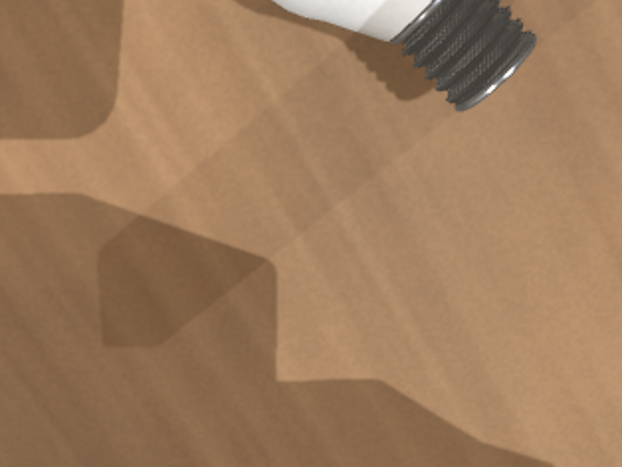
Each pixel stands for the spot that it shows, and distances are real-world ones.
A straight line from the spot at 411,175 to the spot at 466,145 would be 8 millimetres long.
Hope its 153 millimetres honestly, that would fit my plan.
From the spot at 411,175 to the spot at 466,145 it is 8 millimetres.
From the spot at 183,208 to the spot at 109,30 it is 25 millimetres.
